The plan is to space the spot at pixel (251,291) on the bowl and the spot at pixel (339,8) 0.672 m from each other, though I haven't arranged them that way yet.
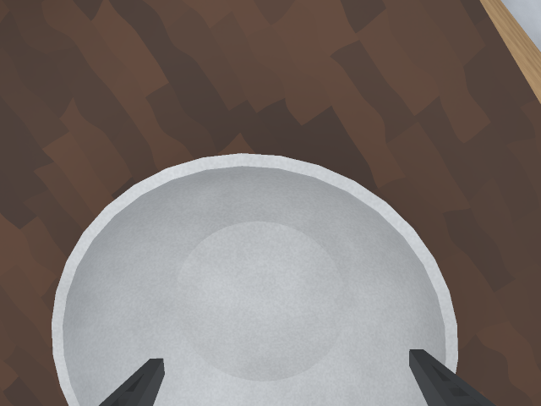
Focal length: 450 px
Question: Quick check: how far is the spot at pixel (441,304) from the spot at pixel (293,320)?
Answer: About 0.053 m.

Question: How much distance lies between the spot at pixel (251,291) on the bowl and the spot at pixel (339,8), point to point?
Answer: About 0.091 m.

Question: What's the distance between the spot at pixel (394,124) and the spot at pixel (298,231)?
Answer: About 0.044 m.

